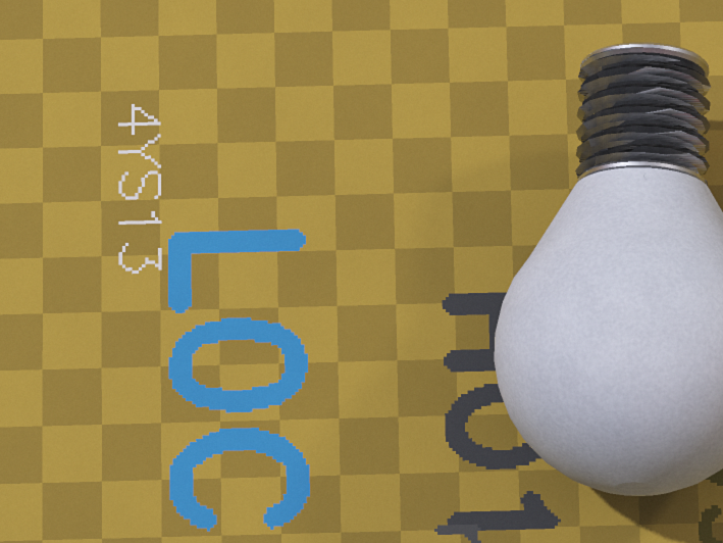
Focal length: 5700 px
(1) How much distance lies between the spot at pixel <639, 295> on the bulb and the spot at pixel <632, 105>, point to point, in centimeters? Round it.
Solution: 5 centimetres
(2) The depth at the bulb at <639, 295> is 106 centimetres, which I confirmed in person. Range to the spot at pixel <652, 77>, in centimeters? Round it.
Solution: 109 centimetres
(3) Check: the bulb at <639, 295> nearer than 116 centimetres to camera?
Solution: yes
